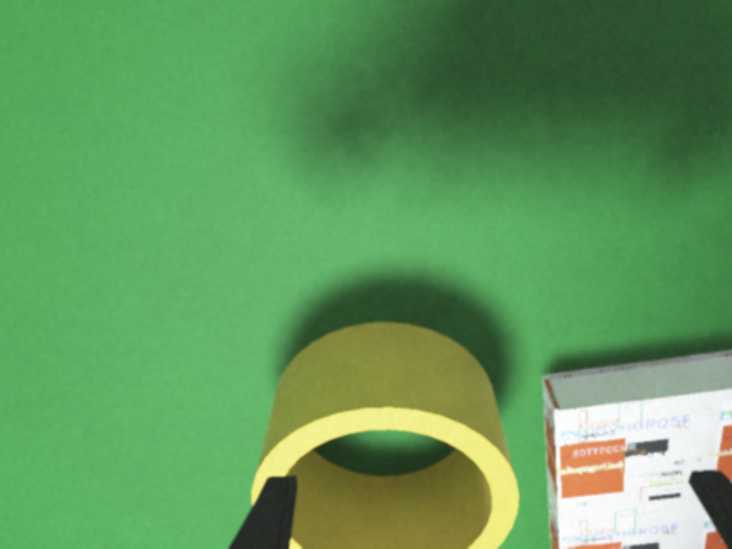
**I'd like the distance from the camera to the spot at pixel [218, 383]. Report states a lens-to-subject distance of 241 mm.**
241 mm.

